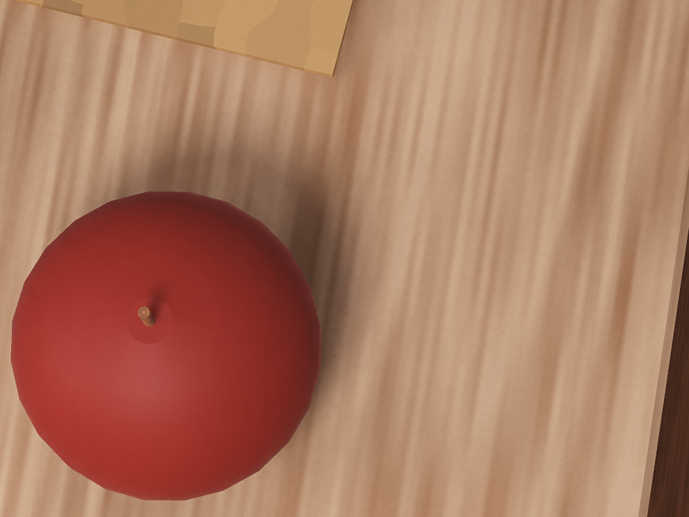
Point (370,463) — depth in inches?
29.1 inches
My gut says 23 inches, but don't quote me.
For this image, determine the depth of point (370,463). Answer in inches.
29.1 inches
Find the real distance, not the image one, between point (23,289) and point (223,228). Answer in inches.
1.8 inches
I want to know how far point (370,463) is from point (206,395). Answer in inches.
2.6 inches
